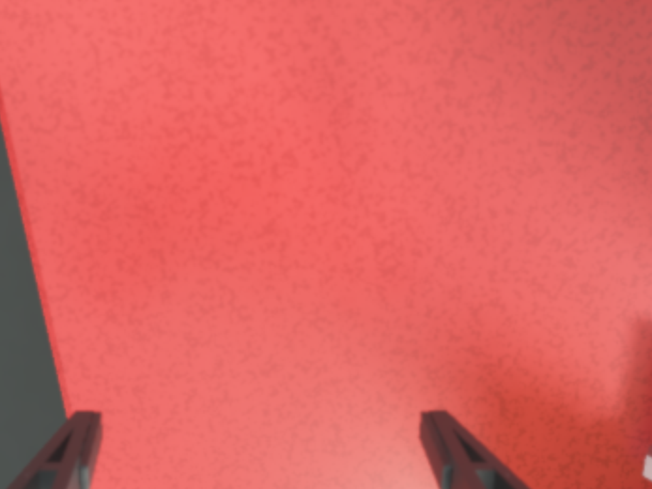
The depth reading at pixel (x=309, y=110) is 193 mm.
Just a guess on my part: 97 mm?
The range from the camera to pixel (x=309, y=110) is 193 mm.
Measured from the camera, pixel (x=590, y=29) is 194 mm away.
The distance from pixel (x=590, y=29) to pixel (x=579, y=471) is 102 mm.
